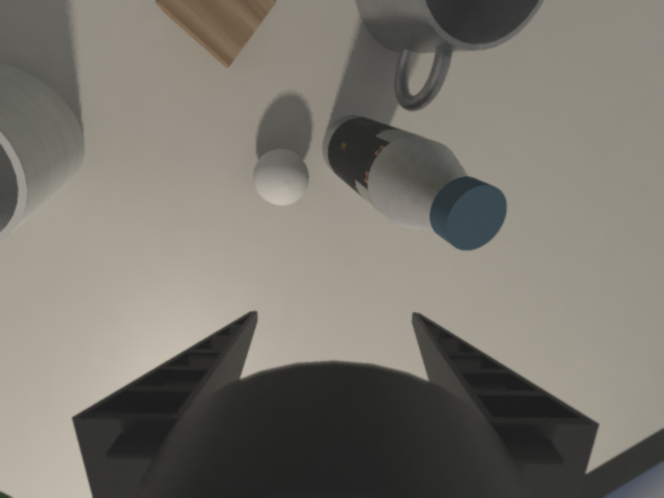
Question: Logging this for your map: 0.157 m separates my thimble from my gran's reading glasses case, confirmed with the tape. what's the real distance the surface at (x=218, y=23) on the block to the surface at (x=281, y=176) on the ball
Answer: 0.091 m

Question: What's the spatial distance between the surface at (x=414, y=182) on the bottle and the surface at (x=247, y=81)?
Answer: 0.146 m

